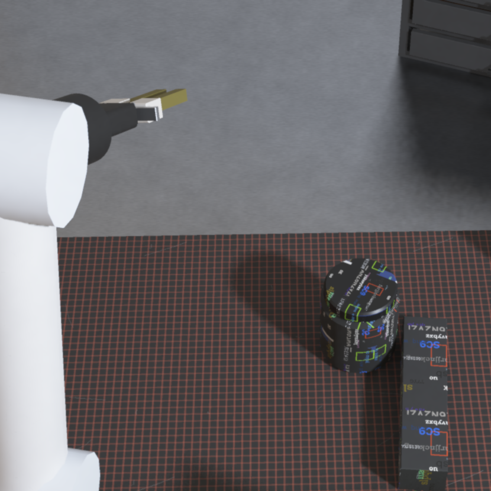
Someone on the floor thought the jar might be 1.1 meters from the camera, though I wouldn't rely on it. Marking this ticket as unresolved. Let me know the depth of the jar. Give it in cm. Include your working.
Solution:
True size ≈ 11.7 cm
Opposite edges: (356, 372), (362, 258)
Size in the image = √((362 − 356)² + (372 − 258)²) = 114 px
Focal length ≈ 1260 px
Depth = focal length × true size / size in the image = 1260 × 11.7 / 114 = 129.3 cm
